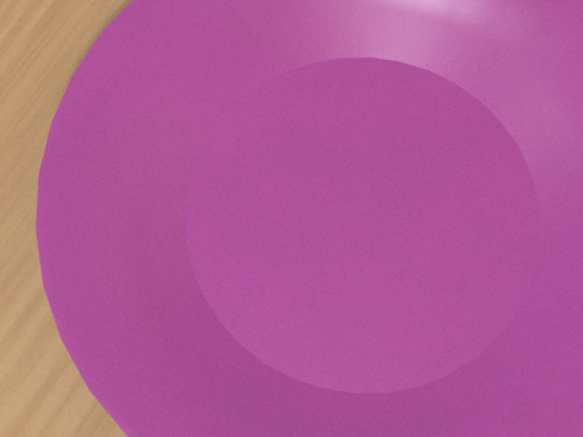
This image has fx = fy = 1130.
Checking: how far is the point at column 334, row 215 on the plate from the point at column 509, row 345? 6.1 cm.
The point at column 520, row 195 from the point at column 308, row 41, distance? 7.8 cm.
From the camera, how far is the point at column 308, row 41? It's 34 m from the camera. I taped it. I think there's been a mix-up: it looks like 33.9 cm, not 34 m.
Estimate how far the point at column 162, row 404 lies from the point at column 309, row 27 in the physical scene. 12.2 cm.
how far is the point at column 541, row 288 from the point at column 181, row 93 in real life 11.7 cm.
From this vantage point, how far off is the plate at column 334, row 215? 32.3 cm.
